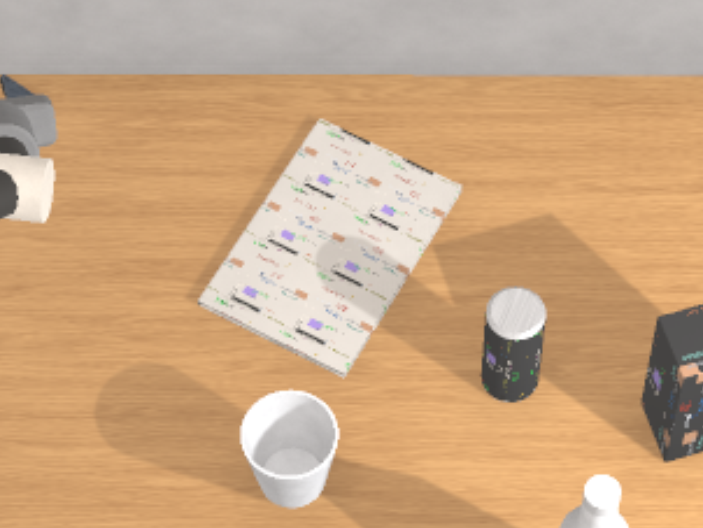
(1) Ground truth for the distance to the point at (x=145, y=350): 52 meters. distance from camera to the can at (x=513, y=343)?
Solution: 2.37 meters
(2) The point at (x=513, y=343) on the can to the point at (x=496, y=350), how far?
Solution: 0.03 meters
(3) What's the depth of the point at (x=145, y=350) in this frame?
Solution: About 2.51 meters, going by the photo. Is 52 meters a typo?
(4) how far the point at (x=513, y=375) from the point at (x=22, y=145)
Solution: 0.49 meters
